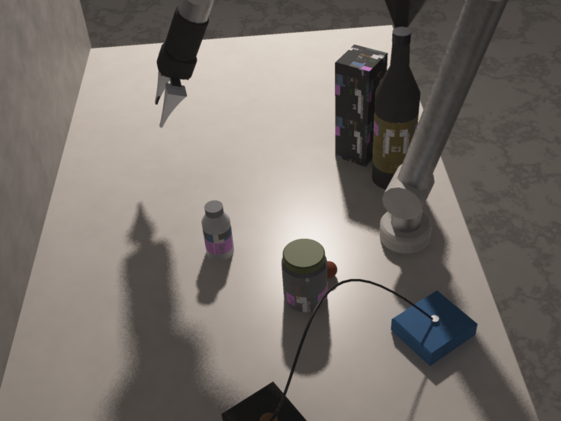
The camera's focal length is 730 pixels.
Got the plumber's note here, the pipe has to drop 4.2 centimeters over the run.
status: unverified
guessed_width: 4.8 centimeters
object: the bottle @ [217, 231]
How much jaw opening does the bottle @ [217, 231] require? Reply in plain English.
Around 4.7 centimeters, I'd say.

